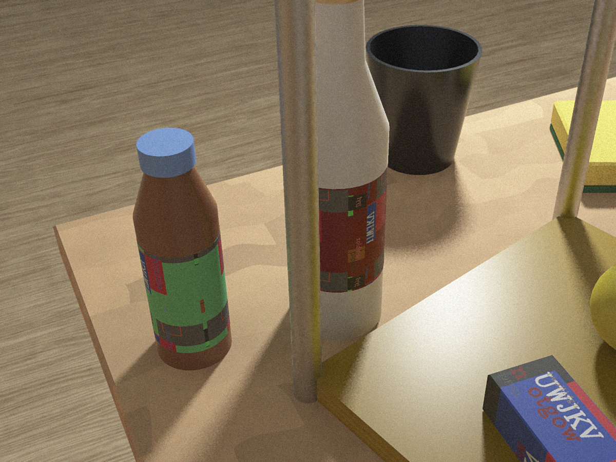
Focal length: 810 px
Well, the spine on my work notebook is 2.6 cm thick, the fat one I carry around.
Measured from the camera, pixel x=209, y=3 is 268.4 cm away.
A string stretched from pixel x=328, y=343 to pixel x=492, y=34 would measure 209.7 cm.
